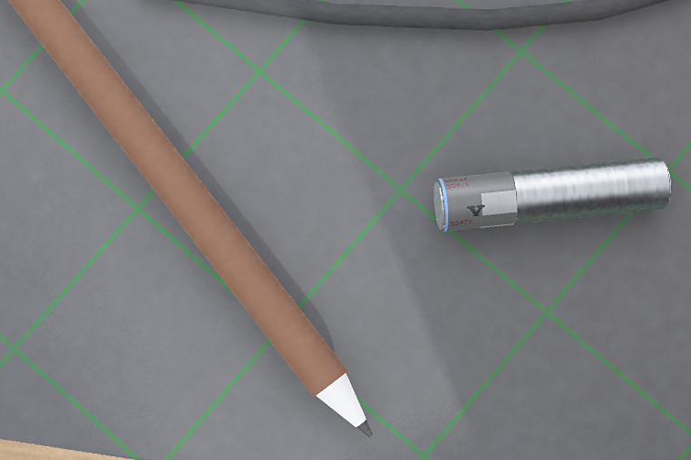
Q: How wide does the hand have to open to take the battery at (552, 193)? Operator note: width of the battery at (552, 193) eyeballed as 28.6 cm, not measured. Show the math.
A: Depth ~ 24.2 cm
Edge pixels: (550, 168), (555, 220)
Span in the image = sqrt((555 - 550)**2 + (220 - 168)**2) = 52 px
Focal length ~ 1250 px
True span = depth * span in the image / focal length = 24.2 * 52 / 1250 = 1.0 cm
